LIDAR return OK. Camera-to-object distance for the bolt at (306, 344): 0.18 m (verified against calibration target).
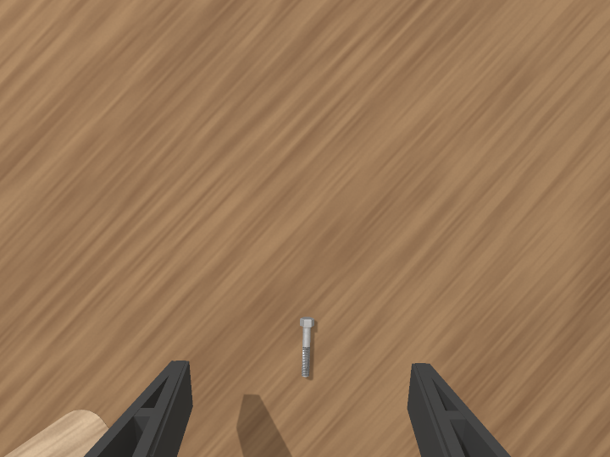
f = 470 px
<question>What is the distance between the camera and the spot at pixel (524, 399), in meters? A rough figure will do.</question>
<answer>Depth: 0.19 m.</answer>
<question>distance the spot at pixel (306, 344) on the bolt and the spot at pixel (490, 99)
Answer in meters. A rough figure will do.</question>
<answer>0.12 m</answer>
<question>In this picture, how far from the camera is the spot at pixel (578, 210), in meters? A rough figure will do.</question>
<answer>Depth: 0.19 m.</answer>
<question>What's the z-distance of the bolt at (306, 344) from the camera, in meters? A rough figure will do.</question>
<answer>According to the information above, 0.18 m.</answer>
